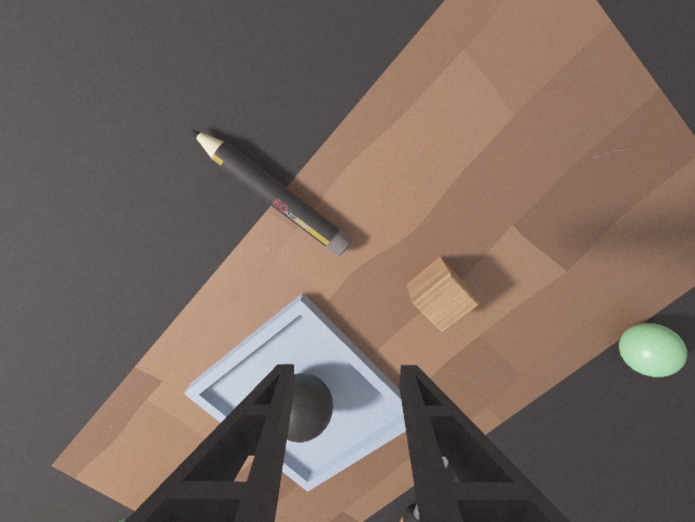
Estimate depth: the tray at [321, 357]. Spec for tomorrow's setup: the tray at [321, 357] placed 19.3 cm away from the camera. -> 23.6 cm
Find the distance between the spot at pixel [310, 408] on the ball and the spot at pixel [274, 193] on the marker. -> 12.2 cm
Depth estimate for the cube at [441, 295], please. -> 19.3 cm
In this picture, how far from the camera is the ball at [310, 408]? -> 20.8 cm
